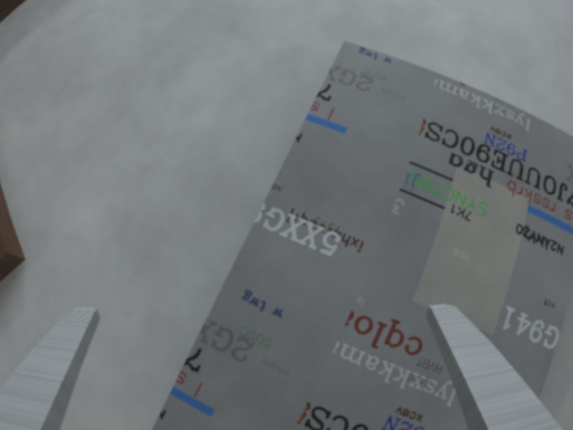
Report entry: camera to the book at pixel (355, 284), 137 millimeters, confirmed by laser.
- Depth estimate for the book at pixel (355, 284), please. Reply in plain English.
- It's 137 millimeters away.
